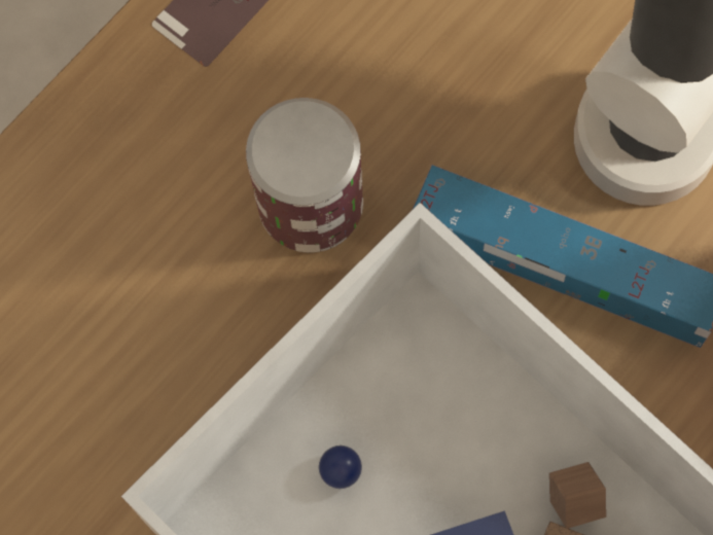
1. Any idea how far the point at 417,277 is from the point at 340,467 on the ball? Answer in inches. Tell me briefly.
About 5.9 inches apart.
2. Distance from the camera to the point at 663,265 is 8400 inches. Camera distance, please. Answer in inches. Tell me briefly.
It looks closer to 46.5 inches, so I'd double-check that 8400 inches.
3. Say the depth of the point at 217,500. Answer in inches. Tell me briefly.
It's about 46.5 inches away.
